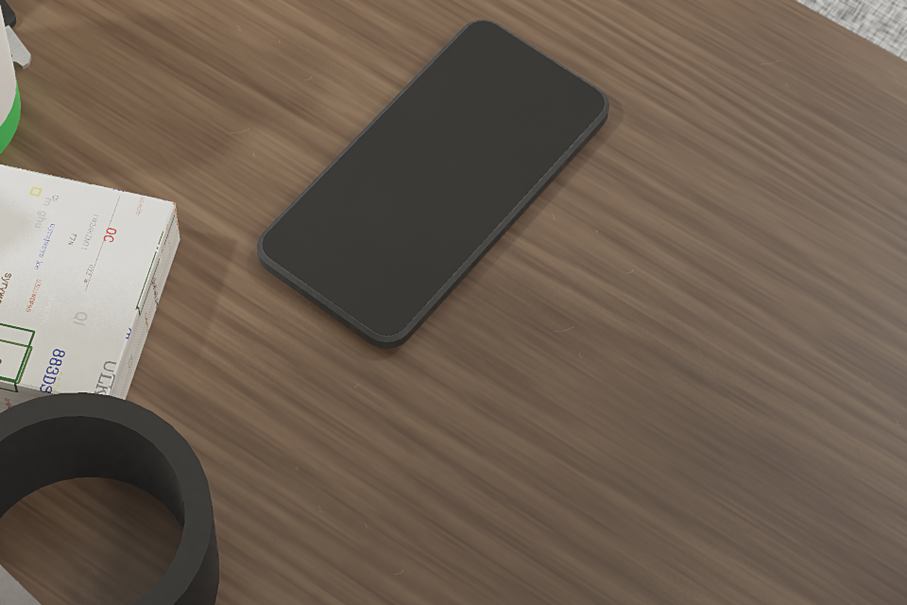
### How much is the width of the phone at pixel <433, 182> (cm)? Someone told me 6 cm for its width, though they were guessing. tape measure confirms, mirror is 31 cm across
Close to 7 cm.

